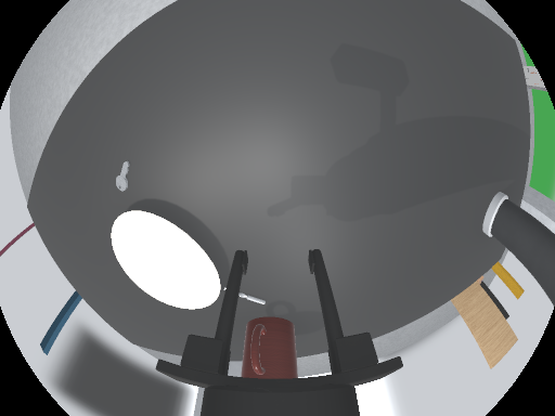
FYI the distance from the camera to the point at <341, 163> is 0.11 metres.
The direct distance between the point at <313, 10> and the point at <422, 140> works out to 0.12 metres.
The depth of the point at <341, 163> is 0.11 metres.
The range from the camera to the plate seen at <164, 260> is 0.14 metres.
